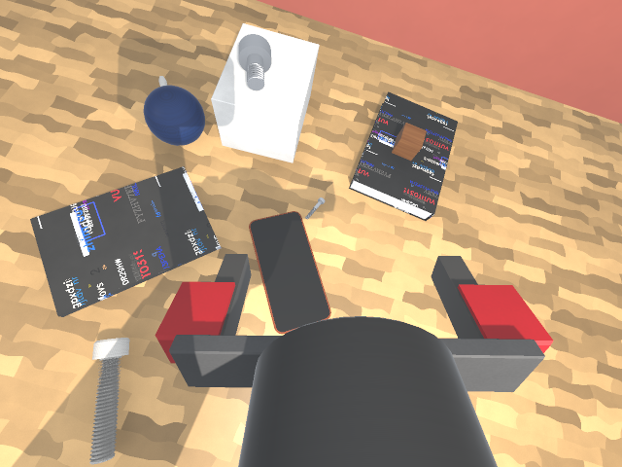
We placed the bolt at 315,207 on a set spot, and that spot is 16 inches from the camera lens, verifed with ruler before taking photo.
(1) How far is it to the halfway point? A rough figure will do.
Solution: 8 inches.
